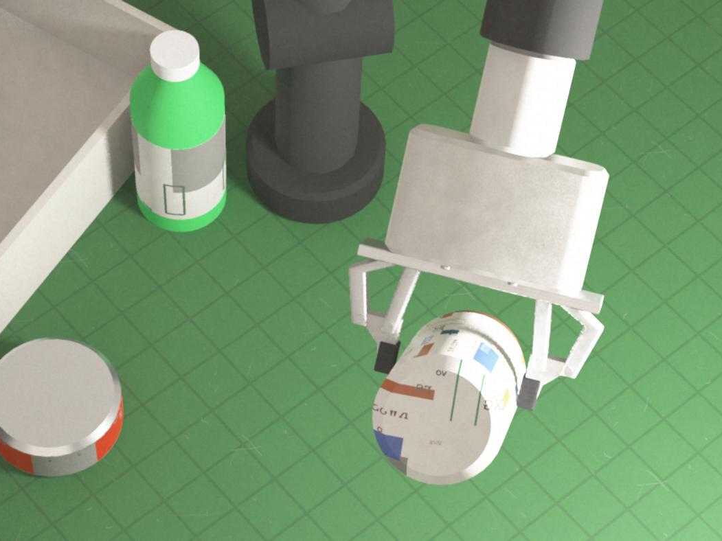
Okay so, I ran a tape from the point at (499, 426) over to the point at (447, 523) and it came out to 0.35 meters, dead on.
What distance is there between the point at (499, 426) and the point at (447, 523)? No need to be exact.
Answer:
I get 0.35 meters.
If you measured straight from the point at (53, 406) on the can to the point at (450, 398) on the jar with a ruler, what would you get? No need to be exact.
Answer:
0.41 meters
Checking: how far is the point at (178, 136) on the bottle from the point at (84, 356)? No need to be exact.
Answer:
0.15 meters
